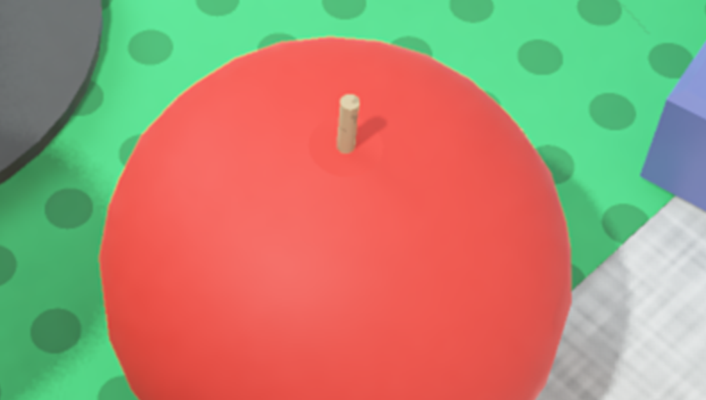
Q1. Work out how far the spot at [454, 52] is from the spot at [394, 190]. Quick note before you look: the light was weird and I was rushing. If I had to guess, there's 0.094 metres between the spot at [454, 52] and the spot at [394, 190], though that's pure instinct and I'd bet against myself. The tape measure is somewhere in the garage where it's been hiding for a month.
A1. It's about 0.1 metres.

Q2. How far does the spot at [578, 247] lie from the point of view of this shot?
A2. The camera is 0.301 metres from the spot at [578, 247].

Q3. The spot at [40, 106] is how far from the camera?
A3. That's 0.306 metres.

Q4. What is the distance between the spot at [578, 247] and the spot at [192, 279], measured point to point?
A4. Somewhere around 0.095 metres.

